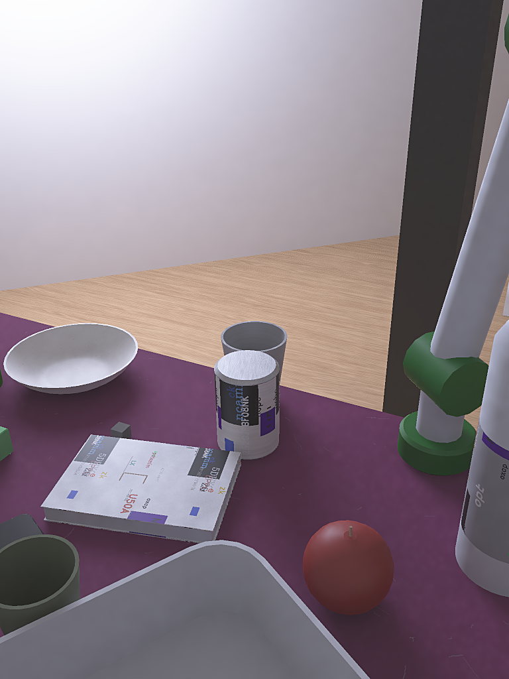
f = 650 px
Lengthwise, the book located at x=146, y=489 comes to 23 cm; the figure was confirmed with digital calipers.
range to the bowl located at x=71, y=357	121 cm.
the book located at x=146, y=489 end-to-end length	23 cm.
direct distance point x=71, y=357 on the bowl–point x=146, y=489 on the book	43 cm.
